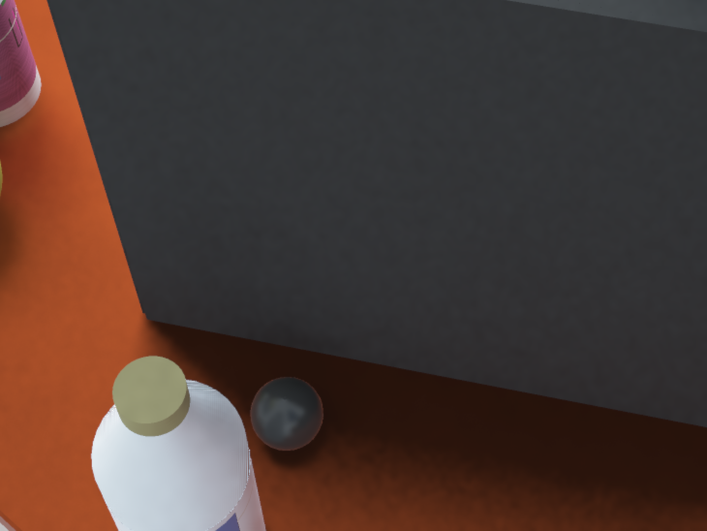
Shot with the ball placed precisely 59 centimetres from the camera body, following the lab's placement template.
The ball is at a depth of 59 centimetres.
